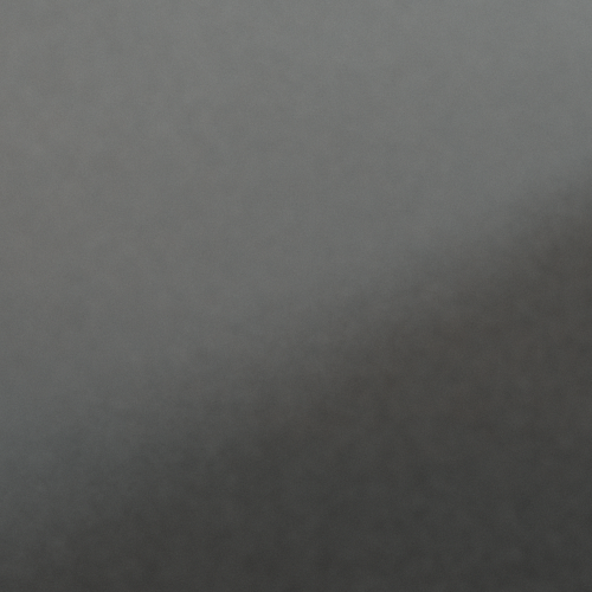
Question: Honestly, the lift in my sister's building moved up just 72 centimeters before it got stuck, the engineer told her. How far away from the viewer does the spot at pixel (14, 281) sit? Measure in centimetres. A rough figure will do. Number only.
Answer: 56

